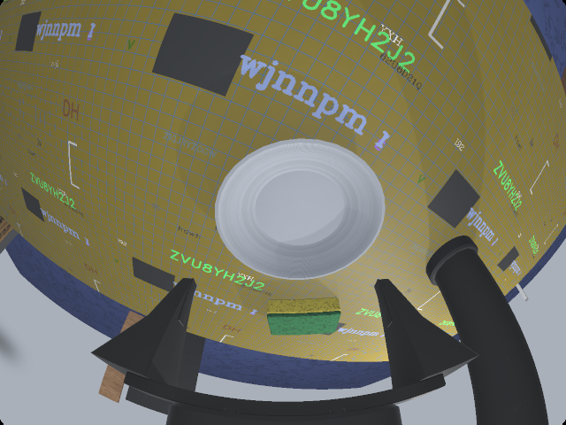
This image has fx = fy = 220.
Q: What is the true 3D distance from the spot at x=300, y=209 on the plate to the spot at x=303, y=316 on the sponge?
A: roughly 161 millimetres
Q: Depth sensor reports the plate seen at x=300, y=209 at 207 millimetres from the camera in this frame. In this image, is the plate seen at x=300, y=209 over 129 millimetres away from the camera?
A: yes
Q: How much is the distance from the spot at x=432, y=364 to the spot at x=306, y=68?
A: roughly 190 millimetres
